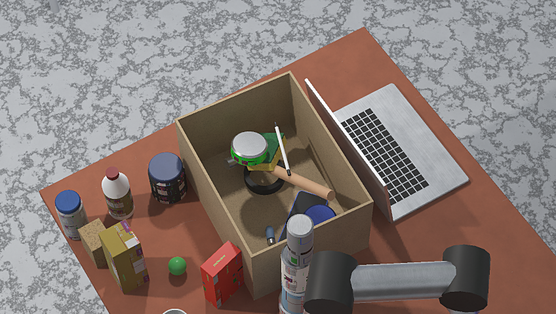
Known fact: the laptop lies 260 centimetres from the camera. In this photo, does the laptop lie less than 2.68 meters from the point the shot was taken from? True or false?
true
